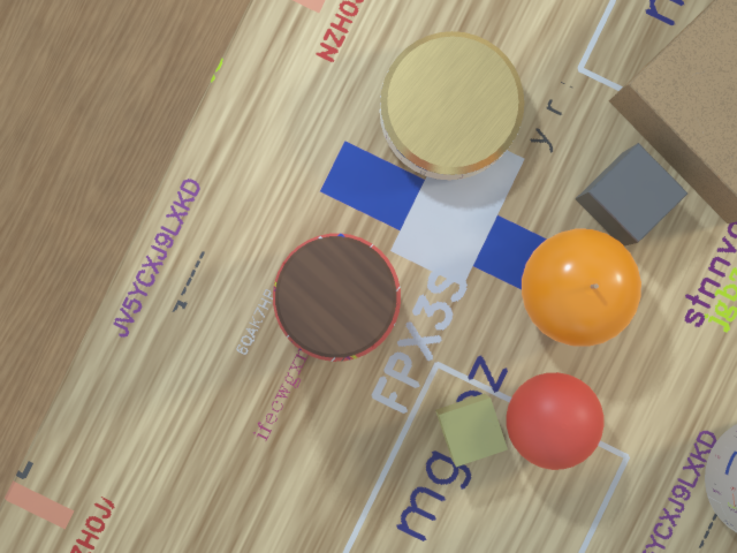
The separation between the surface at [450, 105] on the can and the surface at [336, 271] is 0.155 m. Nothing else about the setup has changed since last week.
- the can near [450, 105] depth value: 0.7 m
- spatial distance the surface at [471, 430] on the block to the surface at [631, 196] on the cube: 0.182 m
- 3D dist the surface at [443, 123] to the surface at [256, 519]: 0.292 m
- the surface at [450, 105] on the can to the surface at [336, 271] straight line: 0.155 m
